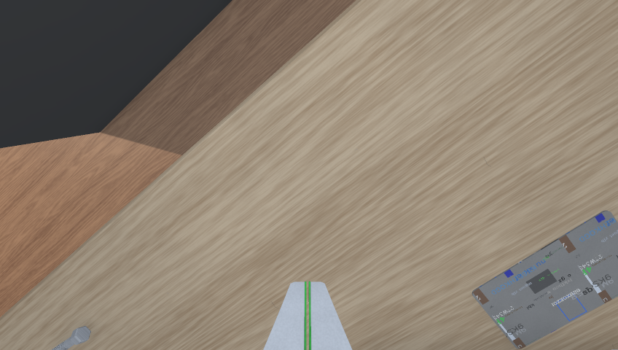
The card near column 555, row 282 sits 0.17 m from the camera.
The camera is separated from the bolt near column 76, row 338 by 0.19 m.
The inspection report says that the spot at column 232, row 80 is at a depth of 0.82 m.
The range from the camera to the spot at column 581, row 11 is 0.14 m.
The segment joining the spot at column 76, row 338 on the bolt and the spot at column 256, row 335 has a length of 0.12 m.
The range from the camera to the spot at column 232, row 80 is 0.82 m.
